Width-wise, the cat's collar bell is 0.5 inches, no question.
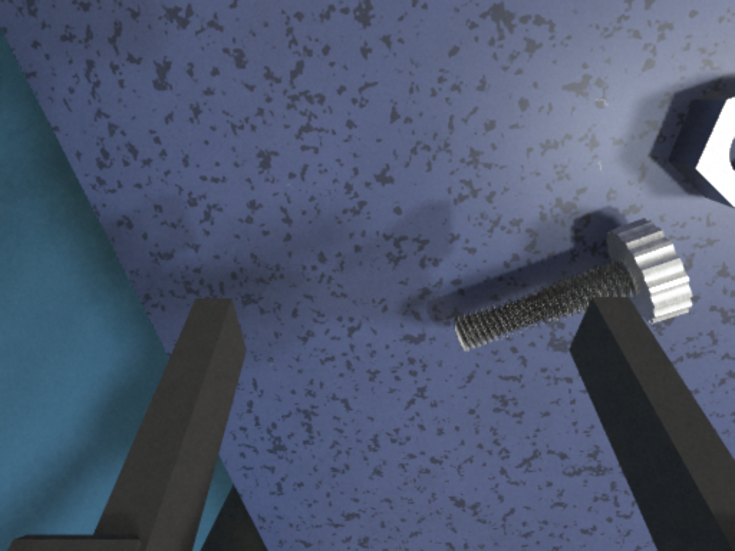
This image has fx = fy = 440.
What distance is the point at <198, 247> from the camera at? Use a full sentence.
The camera sees the point at <198, 247> at a depth of 8.3 inches.
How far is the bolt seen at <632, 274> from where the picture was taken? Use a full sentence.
Along the camera's viewing axis, the bolt seen at <632, 274> is 6.5 inches out.
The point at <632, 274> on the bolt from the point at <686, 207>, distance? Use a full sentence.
Between the point at <632, 274> on the bolt and the point at <686, 207>, the distance is 1.7 inches.
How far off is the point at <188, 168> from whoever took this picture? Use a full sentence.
The point at <188, 168> is at a depth of 7.8 inches.
